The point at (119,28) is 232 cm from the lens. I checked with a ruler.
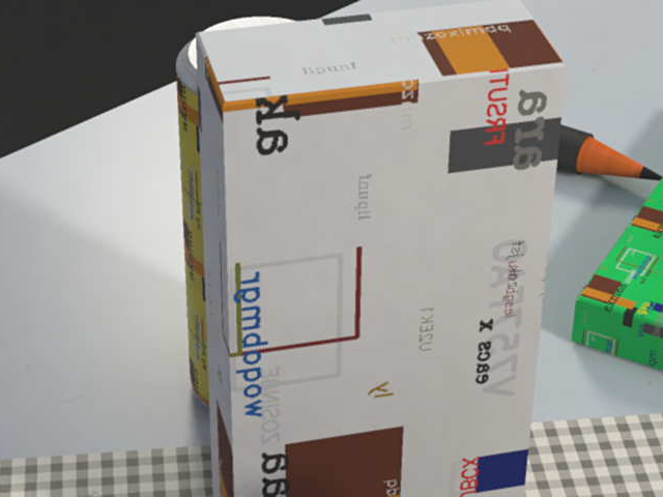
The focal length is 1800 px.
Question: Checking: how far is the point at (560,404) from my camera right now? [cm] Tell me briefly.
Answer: The point at (560,404) has a depth from the camera of 68.4 cm.

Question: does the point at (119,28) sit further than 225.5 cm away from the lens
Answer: Yep

